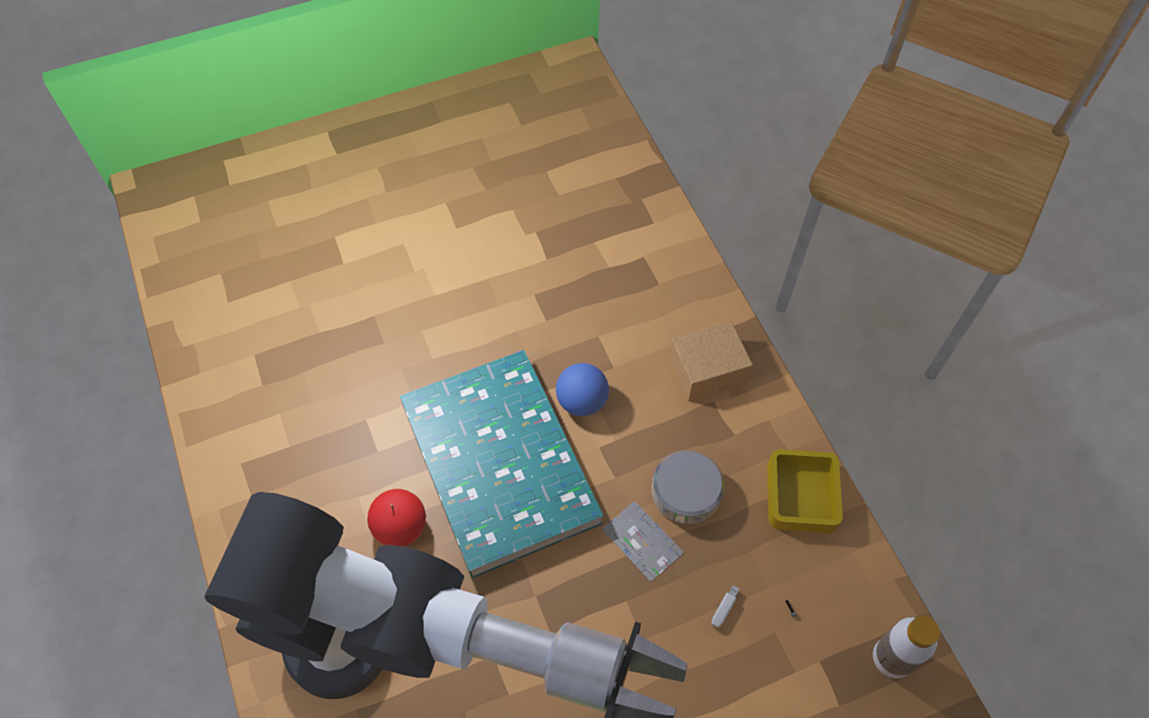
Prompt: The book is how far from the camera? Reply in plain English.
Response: Close to 48.3 in.

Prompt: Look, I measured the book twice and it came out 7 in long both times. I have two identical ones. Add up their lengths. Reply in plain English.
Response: Going by the figure you gave, it's 14 in.

